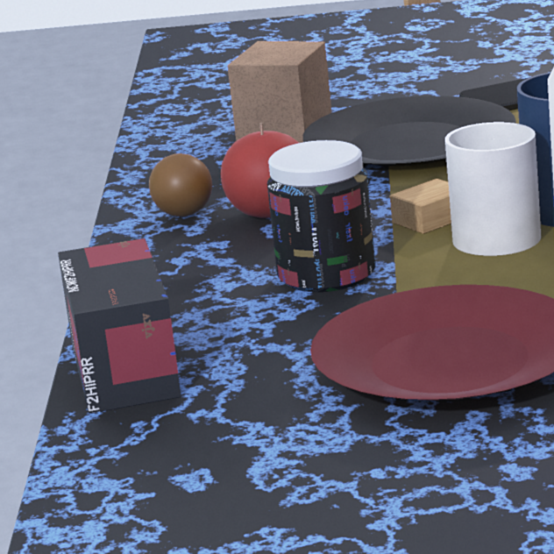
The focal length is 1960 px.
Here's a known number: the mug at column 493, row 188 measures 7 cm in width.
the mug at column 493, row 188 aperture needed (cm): 7
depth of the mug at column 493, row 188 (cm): 153
